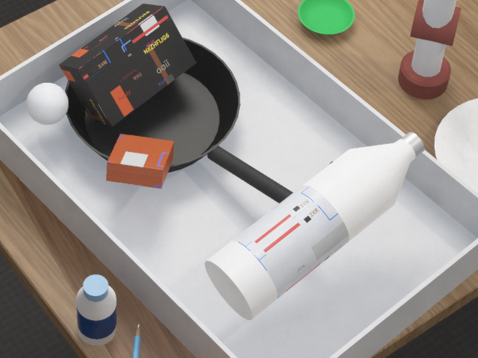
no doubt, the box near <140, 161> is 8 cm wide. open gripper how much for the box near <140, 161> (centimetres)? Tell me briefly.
8 cm

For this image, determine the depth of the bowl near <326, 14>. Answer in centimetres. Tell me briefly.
226 cm.

